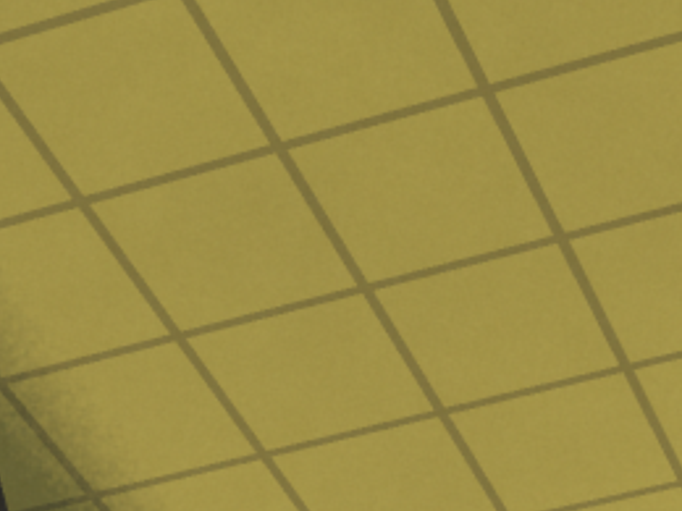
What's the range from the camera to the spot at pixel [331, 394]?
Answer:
It's roughly 21.6 centimetres from the lens.
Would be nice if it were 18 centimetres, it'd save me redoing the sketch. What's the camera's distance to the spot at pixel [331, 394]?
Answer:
It's 21.6 centimetres away.
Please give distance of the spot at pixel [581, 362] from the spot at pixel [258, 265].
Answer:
Just about 3.5 centimetres.
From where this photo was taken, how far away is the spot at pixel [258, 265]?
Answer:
Somewhere near 20.3 centimetres.
